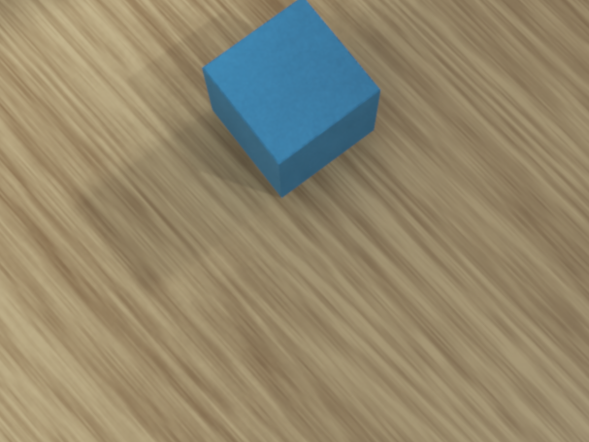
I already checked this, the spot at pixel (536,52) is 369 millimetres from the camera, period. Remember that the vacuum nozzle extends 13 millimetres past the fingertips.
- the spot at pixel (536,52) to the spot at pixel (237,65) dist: 103 millimetres.
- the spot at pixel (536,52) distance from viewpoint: 369 millimetres.
